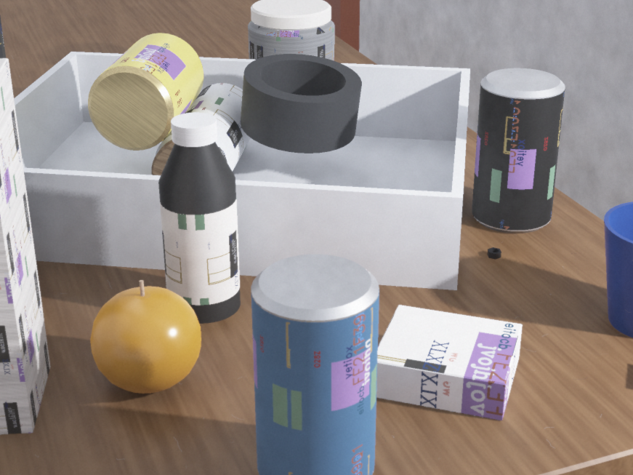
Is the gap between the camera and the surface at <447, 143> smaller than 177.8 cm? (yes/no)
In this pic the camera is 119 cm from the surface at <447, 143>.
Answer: Yes.
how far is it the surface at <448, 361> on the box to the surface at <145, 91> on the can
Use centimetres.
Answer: 42.5 cm
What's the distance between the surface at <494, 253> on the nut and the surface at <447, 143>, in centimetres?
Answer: 27.3 cm
